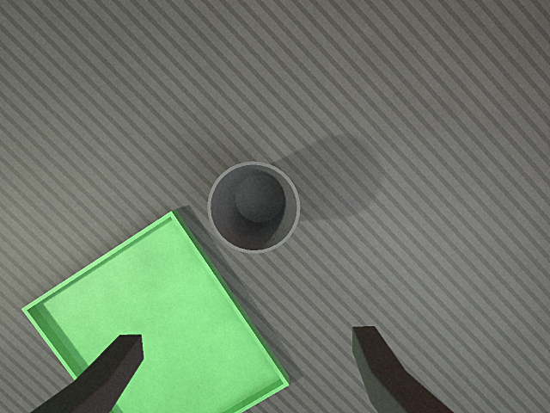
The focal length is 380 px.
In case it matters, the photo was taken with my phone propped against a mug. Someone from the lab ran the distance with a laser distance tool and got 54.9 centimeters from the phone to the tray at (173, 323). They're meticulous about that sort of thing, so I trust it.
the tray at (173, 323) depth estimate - 54.9 centimeters
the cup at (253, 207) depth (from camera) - 52.3 centimeters
